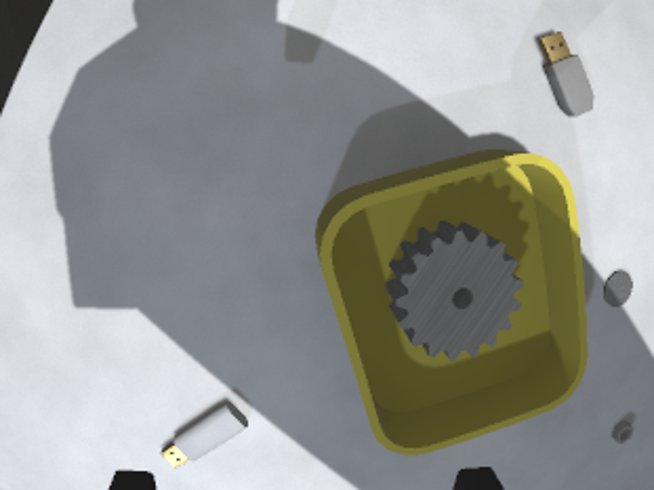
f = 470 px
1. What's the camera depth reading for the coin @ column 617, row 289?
The coin @ column 617, row 289 is at a depth of 22 cm.
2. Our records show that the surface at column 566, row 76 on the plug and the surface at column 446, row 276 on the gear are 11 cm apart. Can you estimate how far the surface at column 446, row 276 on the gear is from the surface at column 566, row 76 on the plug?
The distance from the surface at column 566, row 76 on the plug to the surface at column 446, row 276 on the gear is 11 cm.
